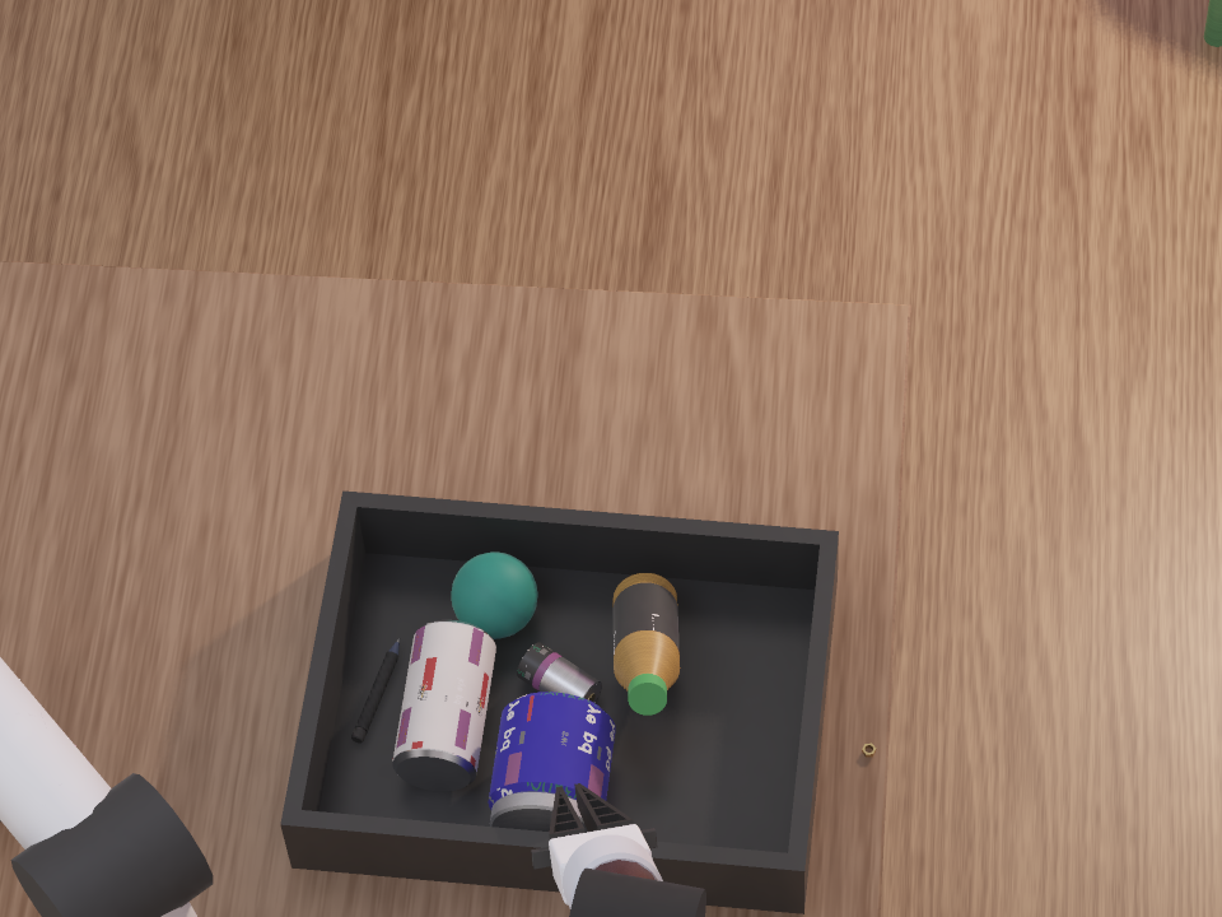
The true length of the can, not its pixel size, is 0.13 m.
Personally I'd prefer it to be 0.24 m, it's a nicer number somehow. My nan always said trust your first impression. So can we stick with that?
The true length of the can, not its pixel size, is 0.13 m.
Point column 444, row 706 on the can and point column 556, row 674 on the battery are 0.1 m apart.
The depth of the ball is 2.88 m.
